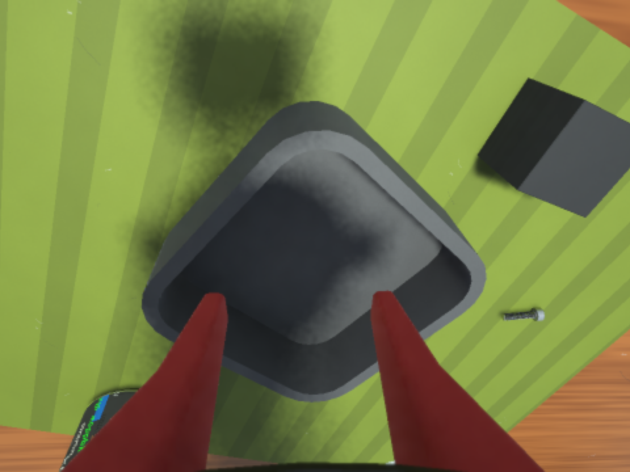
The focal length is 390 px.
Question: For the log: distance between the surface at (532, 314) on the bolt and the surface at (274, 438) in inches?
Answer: 7.4

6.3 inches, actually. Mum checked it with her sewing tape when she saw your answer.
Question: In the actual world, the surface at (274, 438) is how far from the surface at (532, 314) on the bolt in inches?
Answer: 6.3

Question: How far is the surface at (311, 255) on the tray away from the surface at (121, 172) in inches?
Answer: 3

